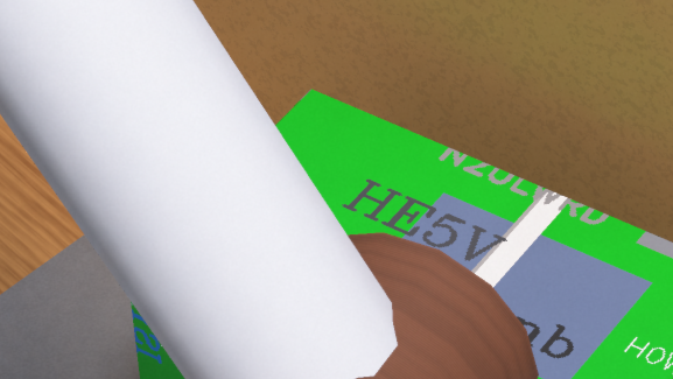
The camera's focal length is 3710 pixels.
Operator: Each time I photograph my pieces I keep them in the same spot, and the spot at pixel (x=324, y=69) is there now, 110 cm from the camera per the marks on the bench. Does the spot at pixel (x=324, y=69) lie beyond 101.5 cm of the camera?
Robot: Yes.
